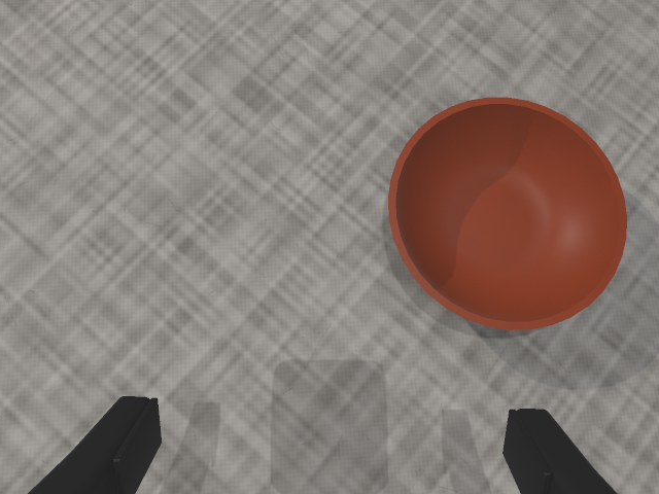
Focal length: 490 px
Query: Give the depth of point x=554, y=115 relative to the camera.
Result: 19.5 cm
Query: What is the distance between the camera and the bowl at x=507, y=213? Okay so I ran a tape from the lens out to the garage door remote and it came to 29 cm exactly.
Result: 20.9 cm
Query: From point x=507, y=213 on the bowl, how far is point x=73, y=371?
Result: 19 cm
